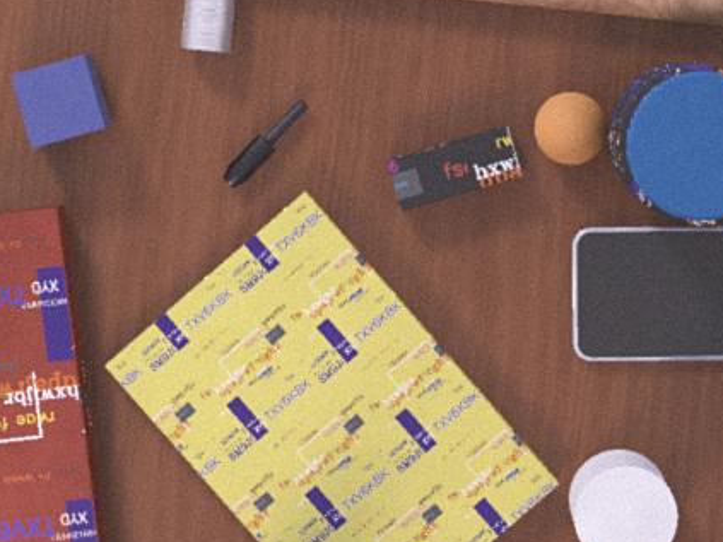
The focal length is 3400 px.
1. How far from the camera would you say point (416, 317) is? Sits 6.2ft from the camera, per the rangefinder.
6.2ft
